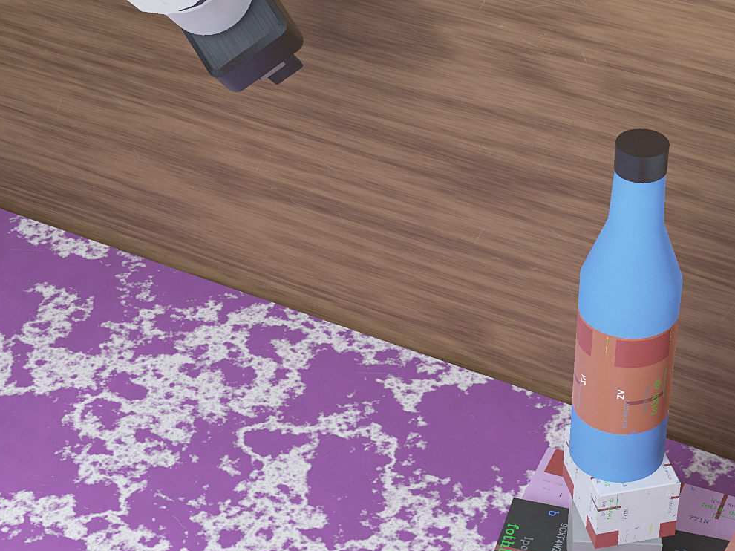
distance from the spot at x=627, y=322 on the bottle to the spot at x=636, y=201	0.076 m
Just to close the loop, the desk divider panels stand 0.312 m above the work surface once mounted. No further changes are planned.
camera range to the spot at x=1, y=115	1.581 m
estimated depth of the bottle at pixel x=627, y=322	1.065 m
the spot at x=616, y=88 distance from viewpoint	1.24 m
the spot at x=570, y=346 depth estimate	1.388 m
